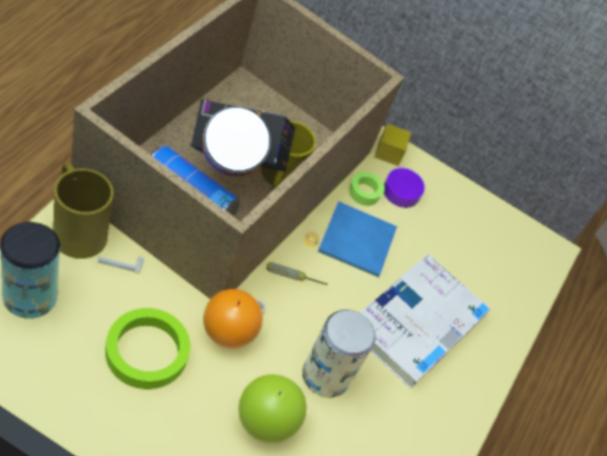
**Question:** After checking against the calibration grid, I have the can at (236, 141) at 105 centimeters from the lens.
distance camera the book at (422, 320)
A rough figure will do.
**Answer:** 112 centimeters

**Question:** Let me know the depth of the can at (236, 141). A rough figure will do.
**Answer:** 105 centimeters

